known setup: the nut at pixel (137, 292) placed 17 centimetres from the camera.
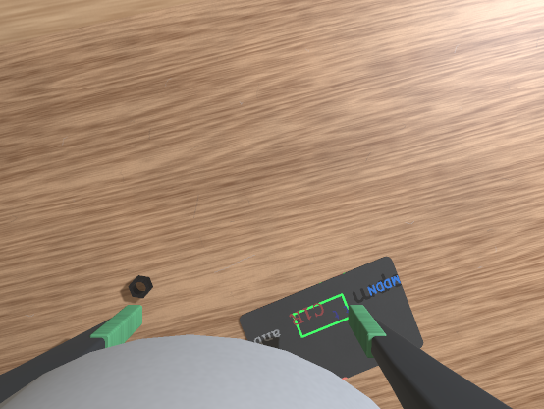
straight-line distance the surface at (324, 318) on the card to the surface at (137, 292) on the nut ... 8.8 centimetres.
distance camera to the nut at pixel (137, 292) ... 17 centimetres.
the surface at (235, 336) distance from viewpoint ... 17.5 centimetres.
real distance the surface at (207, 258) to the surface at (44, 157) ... 8.6 centimetres.
